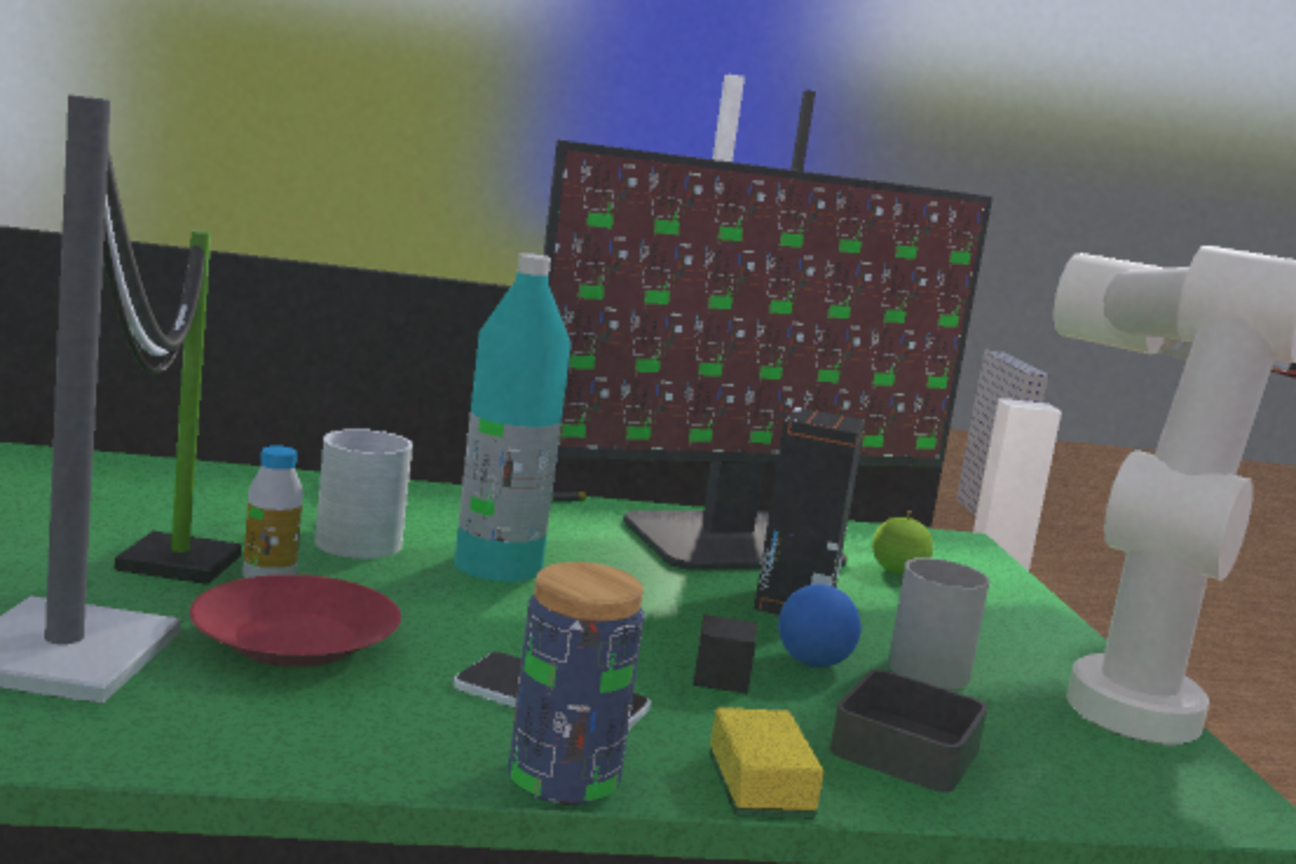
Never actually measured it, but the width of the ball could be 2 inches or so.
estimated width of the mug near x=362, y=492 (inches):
3.3
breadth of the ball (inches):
2.7
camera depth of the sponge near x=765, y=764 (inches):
34.7
